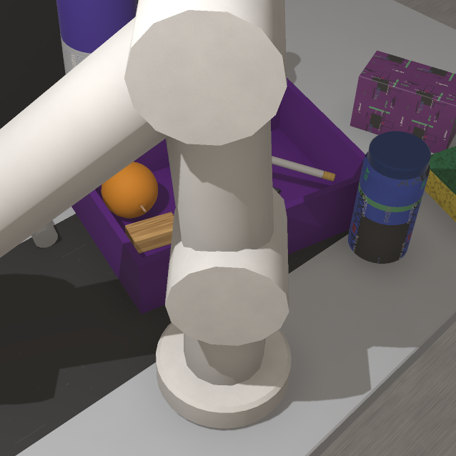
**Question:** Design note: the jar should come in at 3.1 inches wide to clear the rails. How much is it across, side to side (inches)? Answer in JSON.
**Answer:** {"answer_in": 2.6}

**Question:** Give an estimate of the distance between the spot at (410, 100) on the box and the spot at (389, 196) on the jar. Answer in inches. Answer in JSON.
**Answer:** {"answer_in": 9}

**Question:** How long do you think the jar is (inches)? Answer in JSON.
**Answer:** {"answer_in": 5.8}

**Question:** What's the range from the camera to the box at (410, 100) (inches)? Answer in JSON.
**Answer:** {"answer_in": 41.3}

